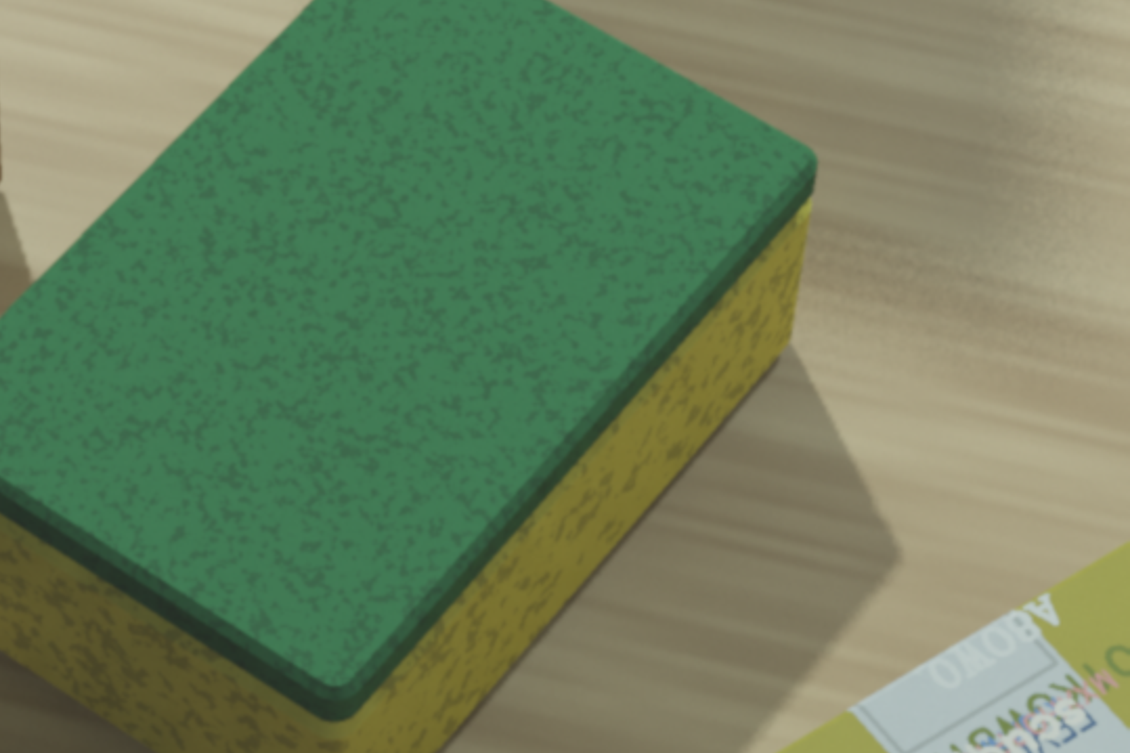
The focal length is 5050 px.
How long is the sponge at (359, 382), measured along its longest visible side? Probably 9.2 centimetres.
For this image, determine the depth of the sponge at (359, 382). Roughly 51.4 centimetres from the viewpoint.
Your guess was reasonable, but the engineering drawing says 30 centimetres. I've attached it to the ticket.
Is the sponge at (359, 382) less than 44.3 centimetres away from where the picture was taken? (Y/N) Y
